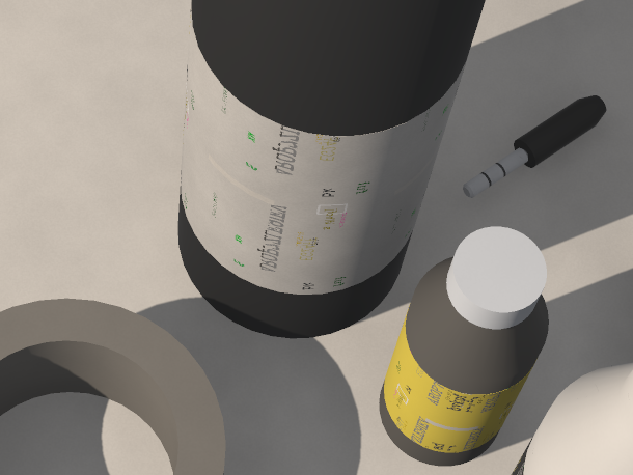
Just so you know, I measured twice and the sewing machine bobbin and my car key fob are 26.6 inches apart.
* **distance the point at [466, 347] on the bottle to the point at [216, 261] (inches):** 4.4
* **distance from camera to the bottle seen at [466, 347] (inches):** 23.8
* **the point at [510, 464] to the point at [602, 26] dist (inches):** 7.8
